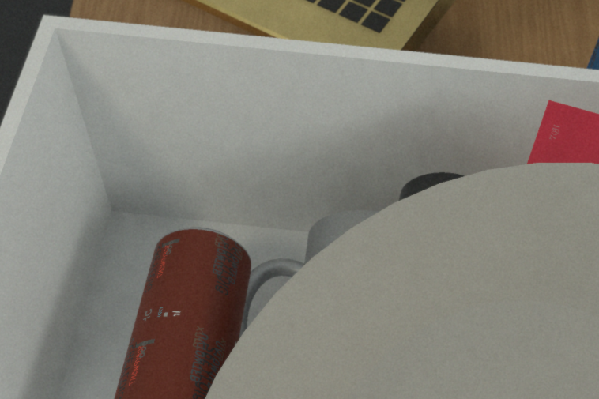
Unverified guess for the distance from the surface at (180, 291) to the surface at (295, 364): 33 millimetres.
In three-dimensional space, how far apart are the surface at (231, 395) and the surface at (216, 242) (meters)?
approximately 0.095 meters
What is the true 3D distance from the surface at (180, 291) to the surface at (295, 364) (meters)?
approximately 0.077 meters
